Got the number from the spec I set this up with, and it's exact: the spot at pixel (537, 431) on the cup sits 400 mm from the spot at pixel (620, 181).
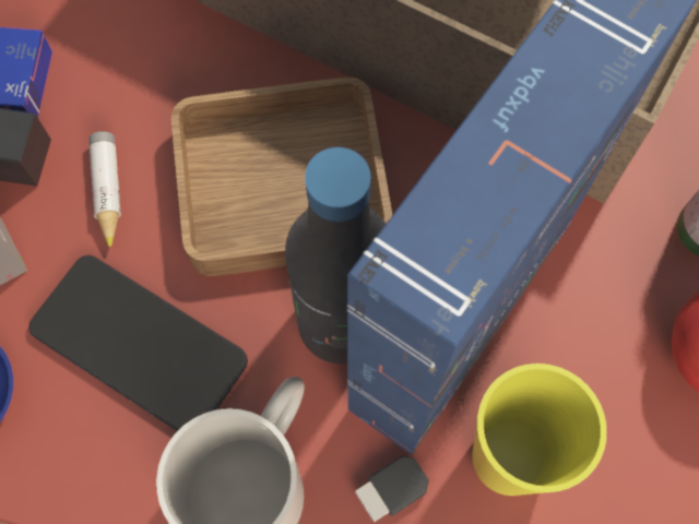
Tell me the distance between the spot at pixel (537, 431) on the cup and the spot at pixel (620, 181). 400 mm
